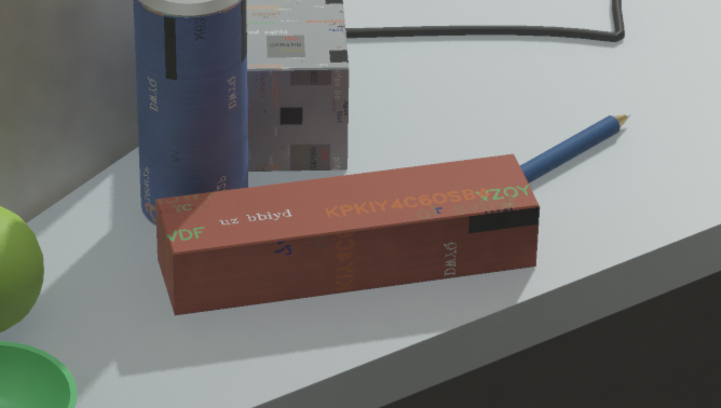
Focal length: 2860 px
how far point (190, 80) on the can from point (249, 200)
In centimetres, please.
6.6 centimeters
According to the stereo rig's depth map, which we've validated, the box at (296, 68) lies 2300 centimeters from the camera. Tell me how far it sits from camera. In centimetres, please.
That 2300 centimeters doesn't fit this picture. I'd estimate 140.5 centimeters.
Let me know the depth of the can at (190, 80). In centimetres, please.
133.6 centimeters
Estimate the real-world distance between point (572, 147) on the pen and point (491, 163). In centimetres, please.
7.6 centimeters
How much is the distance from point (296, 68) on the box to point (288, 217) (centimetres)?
9.4 centimeters
